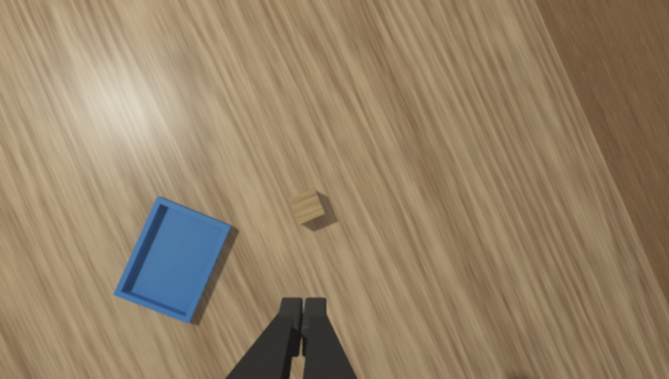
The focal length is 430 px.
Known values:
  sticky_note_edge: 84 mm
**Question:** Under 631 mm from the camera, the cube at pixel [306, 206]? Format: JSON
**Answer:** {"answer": true}

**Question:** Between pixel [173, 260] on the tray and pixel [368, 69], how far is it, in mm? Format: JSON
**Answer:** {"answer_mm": 300}

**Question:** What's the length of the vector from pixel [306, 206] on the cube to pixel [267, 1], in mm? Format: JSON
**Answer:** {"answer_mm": 233}

